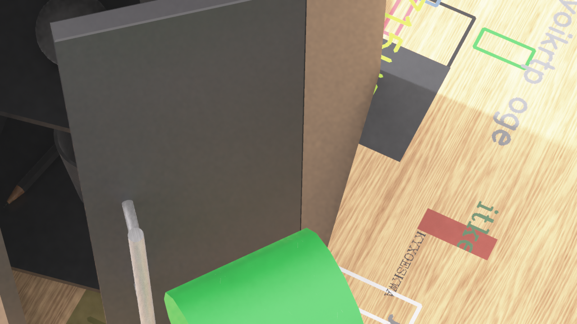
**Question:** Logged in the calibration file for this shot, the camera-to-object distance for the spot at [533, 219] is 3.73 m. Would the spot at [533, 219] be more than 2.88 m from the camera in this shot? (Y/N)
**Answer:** Y

